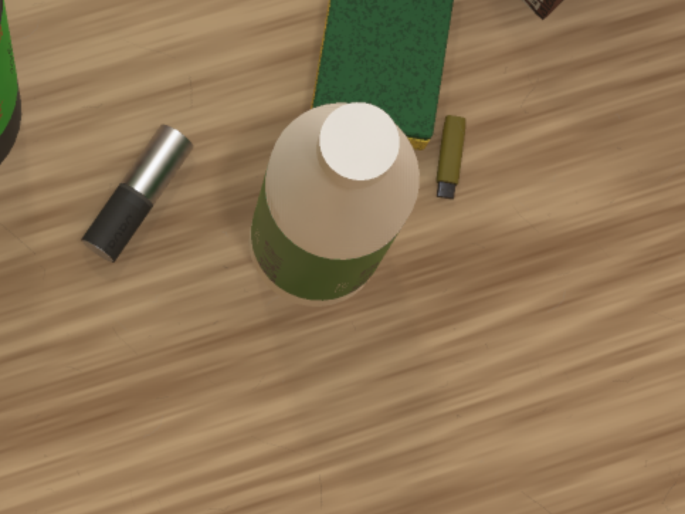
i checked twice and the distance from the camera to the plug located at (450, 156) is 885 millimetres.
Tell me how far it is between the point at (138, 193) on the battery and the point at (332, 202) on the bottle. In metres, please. 0.145
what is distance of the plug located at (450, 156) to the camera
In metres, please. 0.885
